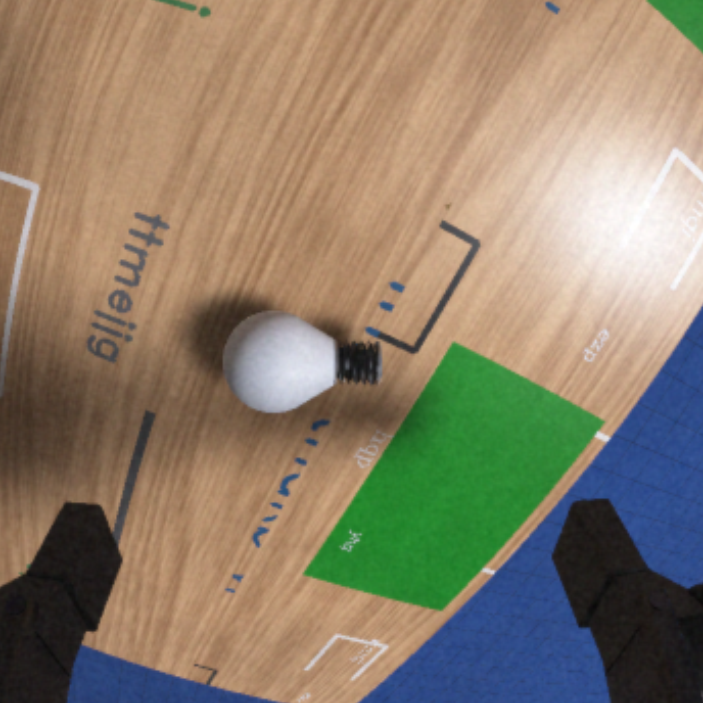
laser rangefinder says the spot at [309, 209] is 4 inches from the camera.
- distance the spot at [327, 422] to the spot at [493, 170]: 3 inches
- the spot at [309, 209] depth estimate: 4 inches
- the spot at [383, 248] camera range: 4 inches
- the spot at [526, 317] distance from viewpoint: 4 inches
